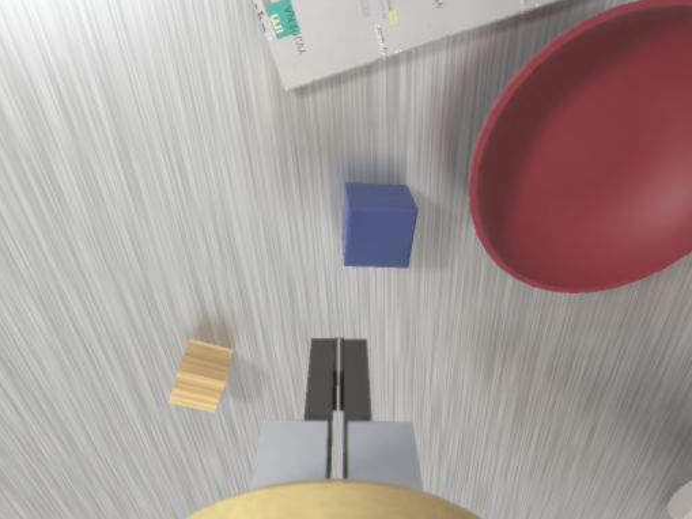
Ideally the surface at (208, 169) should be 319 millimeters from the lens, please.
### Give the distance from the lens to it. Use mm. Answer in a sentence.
It's roughly 223 millimeters from the lens.

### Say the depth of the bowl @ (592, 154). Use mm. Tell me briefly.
Looks like 225 millimeters.

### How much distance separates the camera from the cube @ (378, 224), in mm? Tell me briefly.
Around 208 millimeters.

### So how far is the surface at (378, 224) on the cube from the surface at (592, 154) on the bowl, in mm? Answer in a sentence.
It comes to 116 millimeters.

